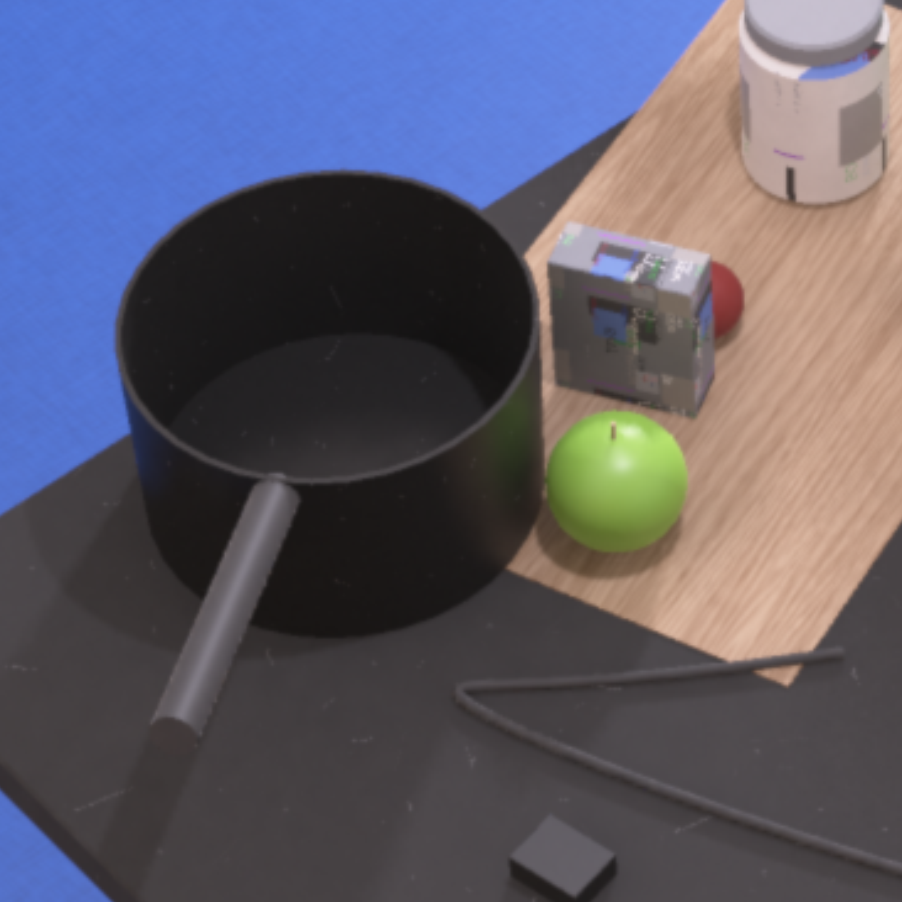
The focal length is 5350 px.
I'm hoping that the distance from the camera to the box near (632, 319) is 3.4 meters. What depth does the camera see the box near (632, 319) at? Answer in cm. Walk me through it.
Actual size ≈ 8.1 cm
Edge pixels: (551, 301), (714, 339)
Apparent size = √((714 − 551)² + (339 − 301)²) = 167 px
Depth = focal length × actual size / apparent size = 5350 × 8.1 / 167 = 259.5 cm
